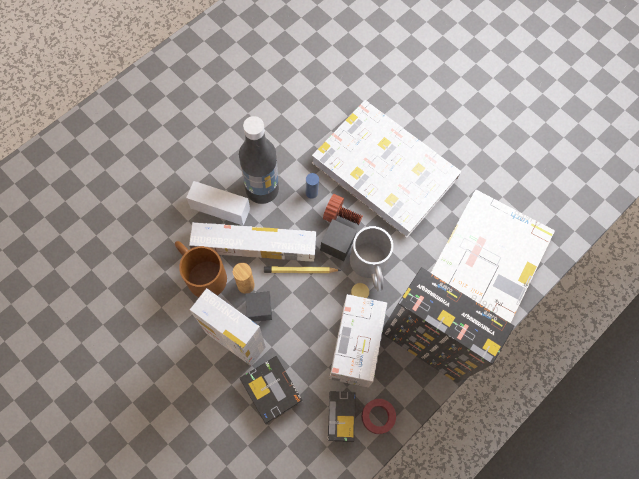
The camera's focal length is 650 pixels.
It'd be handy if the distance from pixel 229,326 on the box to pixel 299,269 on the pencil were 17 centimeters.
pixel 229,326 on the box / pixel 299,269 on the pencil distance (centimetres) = 23
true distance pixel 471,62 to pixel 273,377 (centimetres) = 72
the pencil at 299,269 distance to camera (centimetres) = 111
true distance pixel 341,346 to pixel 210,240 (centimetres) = 29
